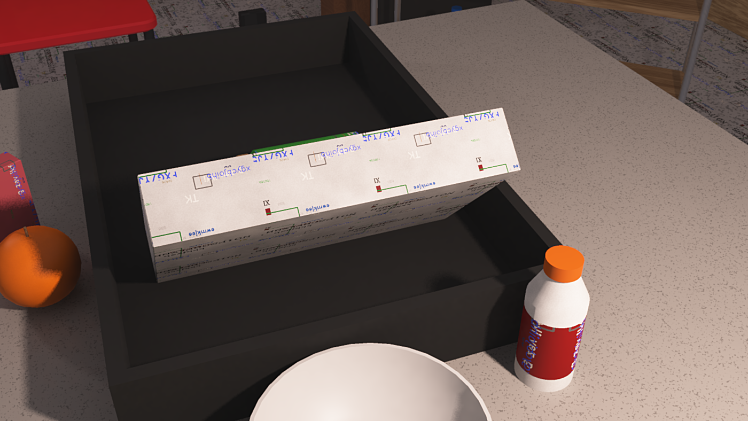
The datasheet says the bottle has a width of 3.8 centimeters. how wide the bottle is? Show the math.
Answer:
True span = 3.8 cm, as given
So the width is 3.8 cm.
